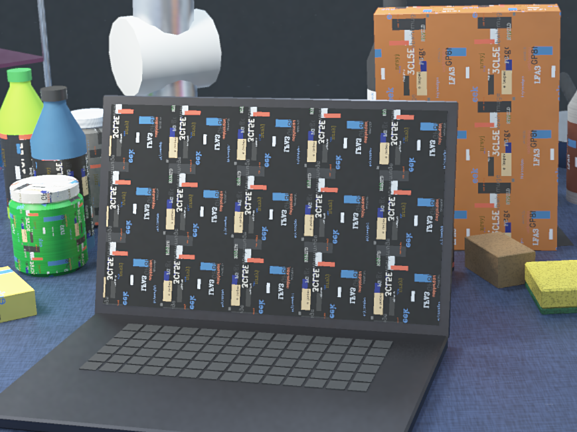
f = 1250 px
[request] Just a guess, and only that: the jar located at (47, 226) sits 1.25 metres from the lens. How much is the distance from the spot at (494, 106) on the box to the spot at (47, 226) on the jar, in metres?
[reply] ~0.51 metres
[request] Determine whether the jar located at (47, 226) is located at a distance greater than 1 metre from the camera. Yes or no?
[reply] yes
